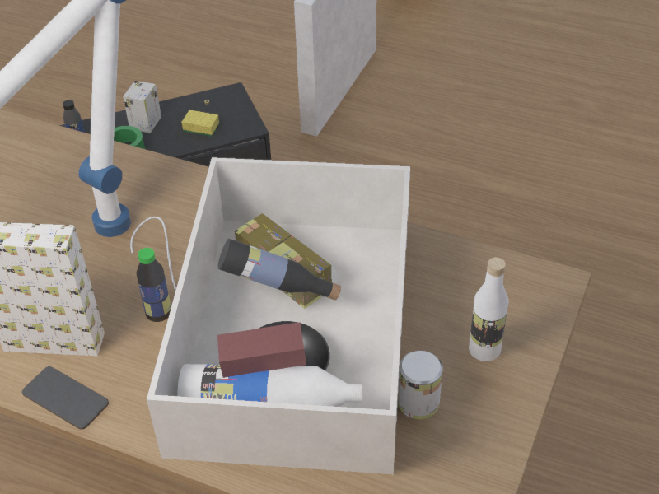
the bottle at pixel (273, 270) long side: 0.24 m
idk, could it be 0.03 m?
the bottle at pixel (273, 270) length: 0.24 m
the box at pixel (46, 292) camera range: 1.79 m
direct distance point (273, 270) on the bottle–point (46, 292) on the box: 0.4 m
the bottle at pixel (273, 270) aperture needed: 0.06 m
